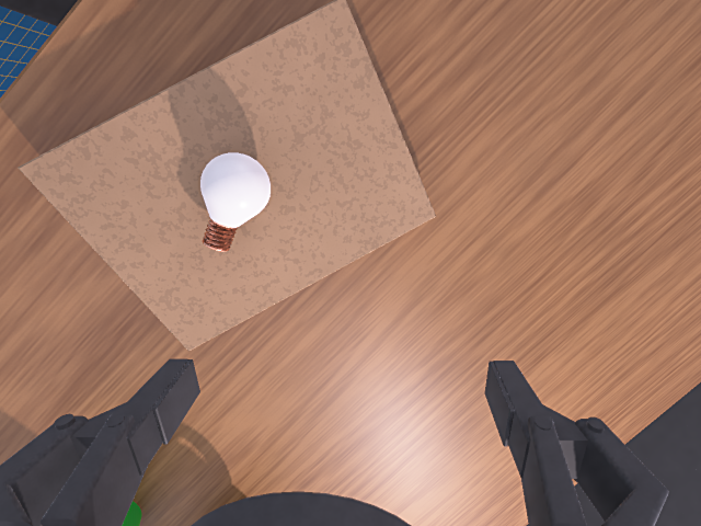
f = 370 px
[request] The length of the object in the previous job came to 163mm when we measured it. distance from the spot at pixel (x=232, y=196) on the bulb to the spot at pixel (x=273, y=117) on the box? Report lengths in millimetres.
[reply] 50
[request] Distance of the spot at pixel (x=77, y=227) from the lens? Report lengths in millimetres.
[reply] 197
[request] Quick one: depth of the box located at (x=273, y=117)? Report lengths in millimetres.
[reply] 191
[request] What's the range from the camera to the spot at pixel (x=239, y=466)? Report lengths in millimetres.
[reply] 303
